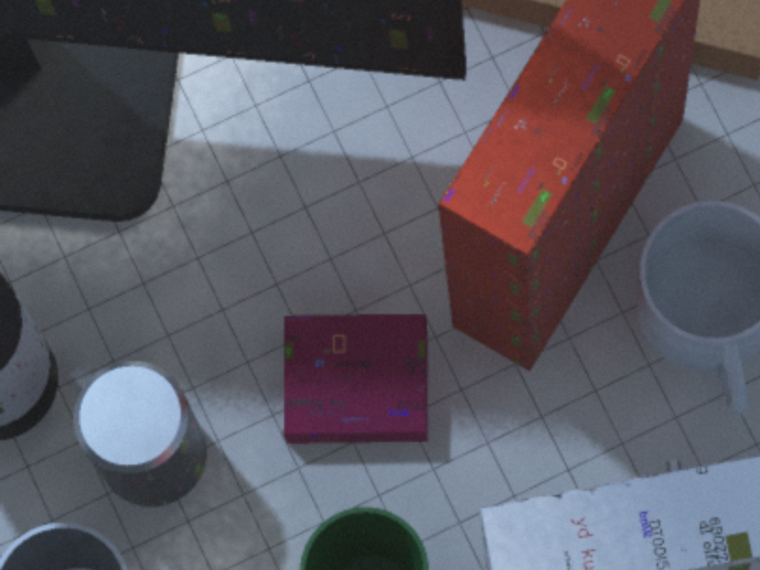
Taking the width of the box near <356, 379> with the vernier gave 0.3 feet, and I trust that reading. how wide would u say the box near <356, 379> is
0.3 feet
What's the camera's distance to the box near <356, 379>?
7.2 feet
